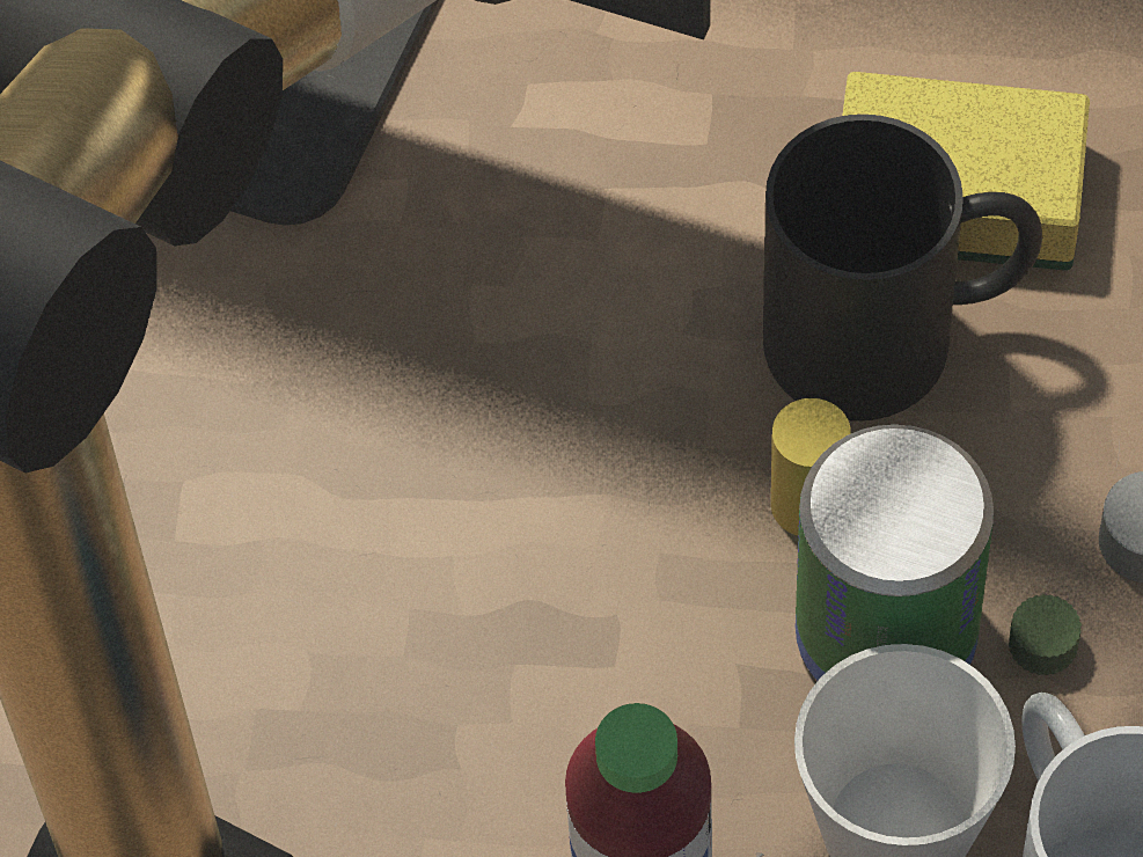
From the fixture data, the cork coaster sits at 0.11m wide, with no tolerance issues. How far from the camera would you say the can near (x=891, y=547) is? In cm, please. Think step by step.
Actual span ≈ 7.2 cm
Edges: (799, 550), (988, 557)
Span in the image = sqrt((988 - 799)^2 + (557 - 550)^2) = 189 px
Focal length ≈ 3810 px
Depth = focal length * actual span / span in the image = 3810 * 7.2 / 189 = 145.1 cm
